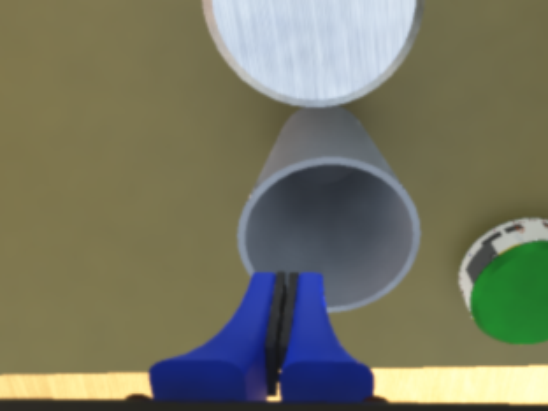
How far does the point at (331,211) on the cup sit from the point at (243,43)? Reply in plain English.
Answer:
The point at (331,211) on the cup and the point at (243,43) are 13.6 cm apart.
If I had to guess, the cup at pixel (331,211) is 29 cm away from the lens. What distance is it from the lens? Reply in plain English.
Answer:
The camera depth at the cup at pixel (331,211) is 28.3 cm.
